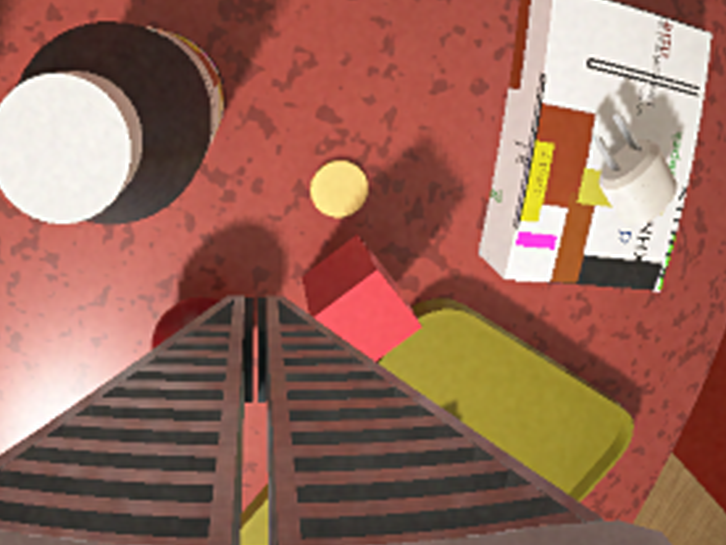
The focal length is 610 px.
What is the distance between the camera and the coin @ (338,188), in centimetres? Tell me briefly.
25 centimetres or so.
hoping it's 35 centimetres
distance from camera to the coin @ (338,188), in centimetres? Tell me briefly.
Approximately 25 centimetres.
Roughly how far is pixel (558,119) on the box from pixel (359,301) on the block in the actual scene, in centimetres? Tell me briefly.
Around 11 centimetres, point to point.
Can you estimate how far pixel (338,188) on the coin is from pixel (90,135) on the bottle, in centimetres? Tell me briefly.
Around 15 centimetres.
